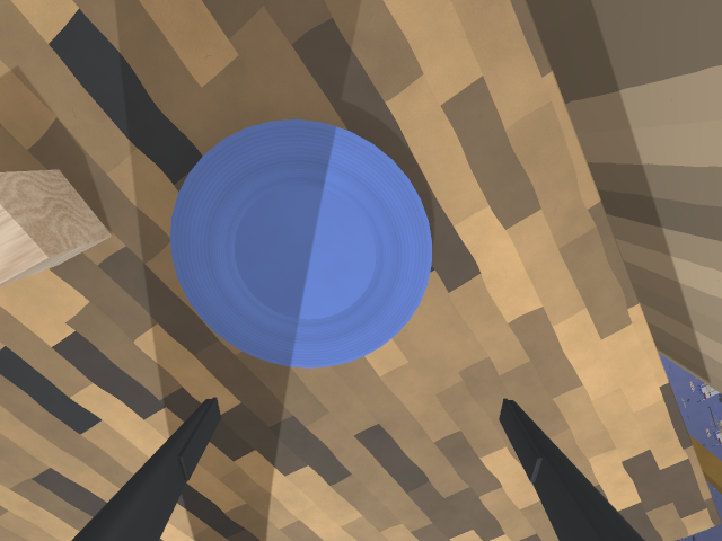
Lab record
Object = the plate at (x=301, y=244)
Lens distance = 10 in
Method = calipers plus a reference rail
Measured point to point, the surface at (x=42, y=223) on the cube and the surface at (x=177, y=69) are 5 in apart.
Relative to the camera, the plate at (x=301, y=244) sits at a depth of 10 in.
